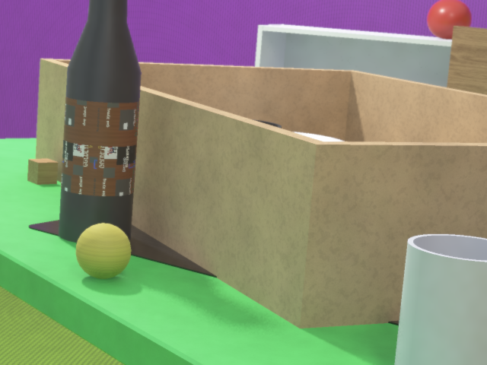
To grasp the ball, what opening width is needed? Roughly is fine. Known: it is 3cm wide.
3cm.
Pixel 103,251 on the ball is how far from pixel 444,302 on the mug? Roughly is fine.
Roughly 21cm.
